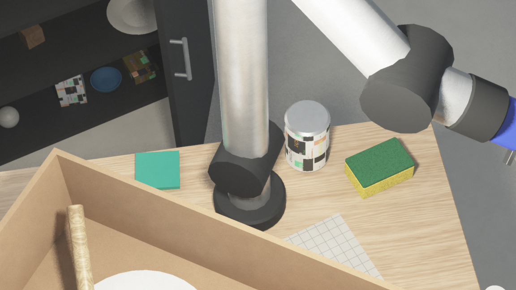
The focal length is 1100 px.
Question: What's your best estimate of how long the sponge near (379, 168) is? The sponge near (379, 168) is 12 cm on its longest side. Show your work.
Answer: Real span = 12.0 cm (as stated)
No estimate is needed, so the answer is 12.0 cm.
